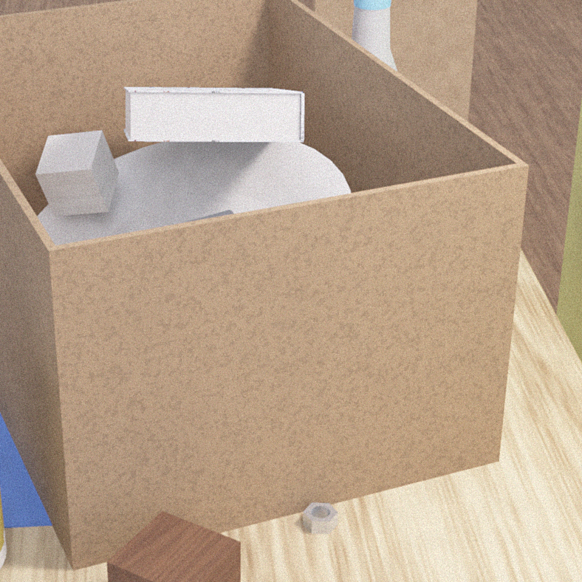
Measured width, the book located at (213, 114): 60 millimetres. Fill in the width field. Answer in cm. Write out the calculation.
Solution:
Physical size = 6.0 cm (from the question)
There's nothing to calculate: the width is 6.0 cm.
